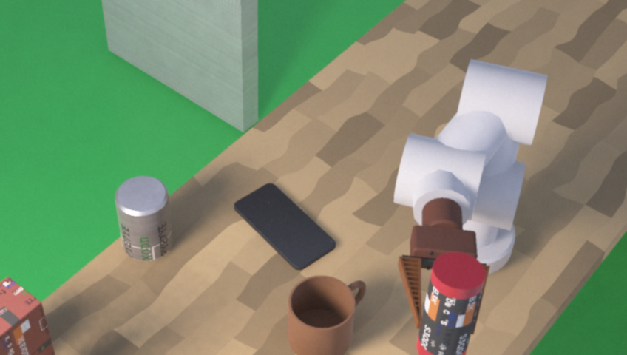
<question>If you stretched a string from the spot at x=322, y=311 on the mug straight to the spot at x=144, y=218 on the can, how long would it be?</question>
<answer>About 28cm</answer>
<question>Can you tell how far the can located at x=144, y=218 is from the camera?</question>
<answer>About 149cm</answer>
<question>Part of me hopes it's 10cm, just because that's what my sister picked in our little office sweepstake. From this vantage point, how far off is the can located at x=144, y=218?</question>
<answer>About 149cm</answer>
